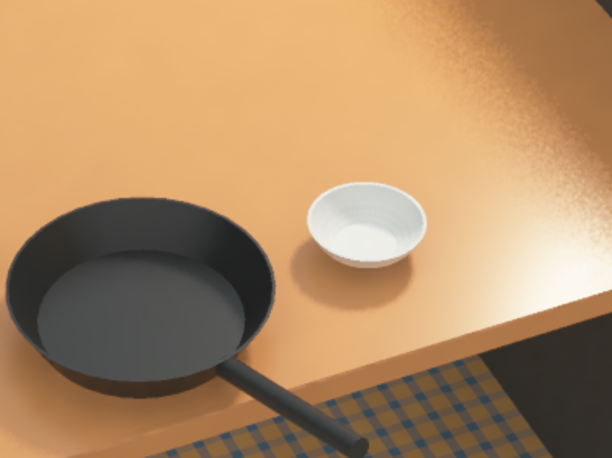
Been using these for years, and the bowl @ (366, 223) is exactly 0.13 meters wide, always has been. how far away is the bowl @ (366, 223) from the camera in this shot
2.92 meters
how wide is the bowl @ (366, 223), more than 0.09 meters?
yes
